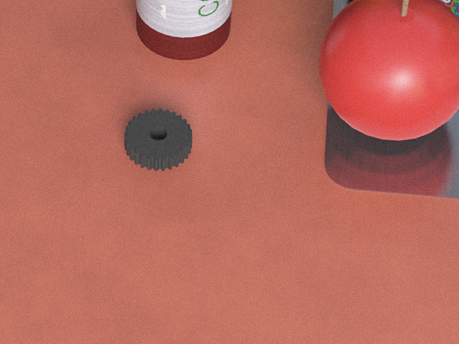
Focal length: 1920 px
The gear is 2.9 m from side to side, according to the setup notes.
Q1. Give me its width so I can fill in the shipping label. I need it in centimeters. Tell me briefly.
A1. That 2.9 m doesn't fit this picture. I'd estimate 2.9 centimeters.

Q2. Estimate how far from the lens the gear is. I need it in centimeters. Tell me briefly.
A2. That's 82.1 centimeters.

